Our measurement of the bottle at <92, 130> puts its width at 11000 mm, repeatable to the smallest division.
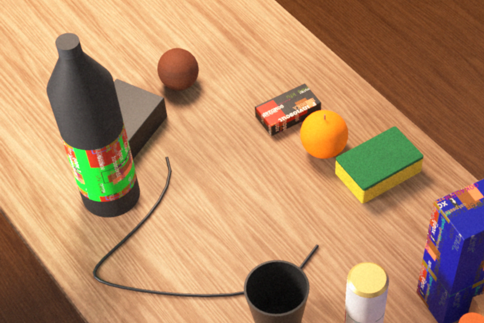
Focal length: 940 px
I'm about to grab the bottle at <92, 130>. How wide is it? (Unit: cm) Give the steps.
11000 mm can't be right, so I'll go by the picture.
Depth: about 127.2 cm
Opposite edges: (60, 134), (121, 114)
Apparent size = sqrt((121 - 60)^2 + (134 - 114)^2) = 64 px
True size = depth * apparent size / focal length = 127.2 * 64 / 940 = 8.7 cm
